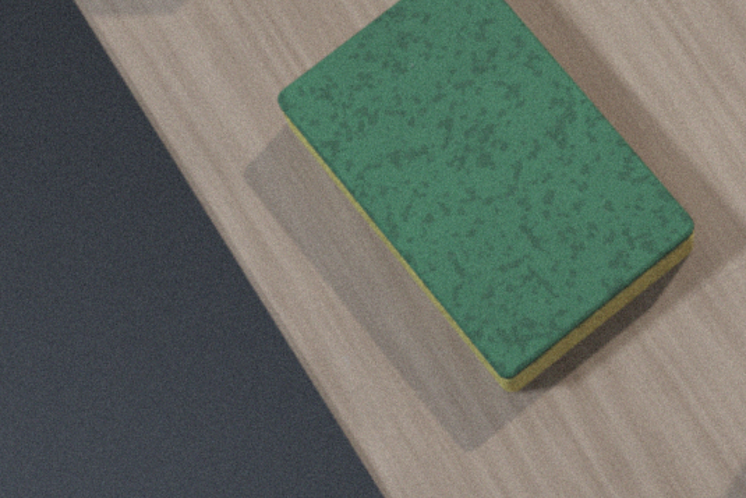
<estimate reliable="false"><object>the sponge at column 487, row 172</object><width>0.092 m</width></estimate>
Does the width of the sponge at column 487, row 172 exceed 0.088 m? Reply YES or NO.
NO
